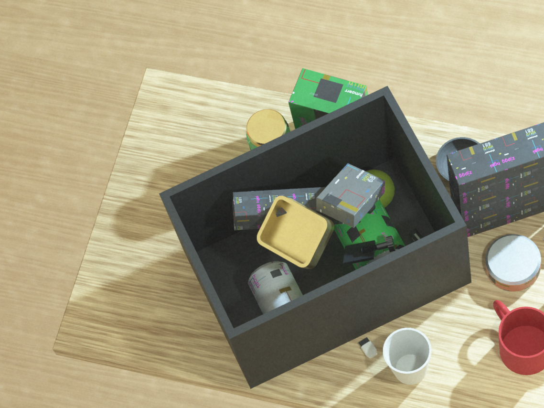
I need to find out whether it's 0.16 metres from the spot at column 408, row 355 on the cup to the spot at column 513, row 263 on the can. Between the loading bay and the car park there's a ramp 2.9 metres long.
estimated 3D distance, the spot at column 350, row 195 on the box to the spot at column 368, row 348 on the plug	0.26 metres
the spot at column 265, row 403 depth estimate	3.67 metres
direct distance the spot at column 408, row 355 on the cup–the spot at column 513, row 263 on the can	0.21 metres
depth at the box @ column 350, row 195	2.81 metres
